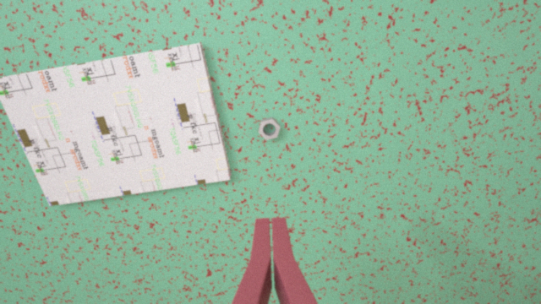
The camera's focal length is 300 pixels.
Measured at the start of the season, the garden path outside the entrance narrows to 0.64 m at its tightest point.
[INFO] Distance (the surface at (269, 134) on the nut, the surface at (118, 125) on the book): 0.148 m
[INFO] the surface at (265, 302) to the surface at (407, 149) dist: 0.248 m
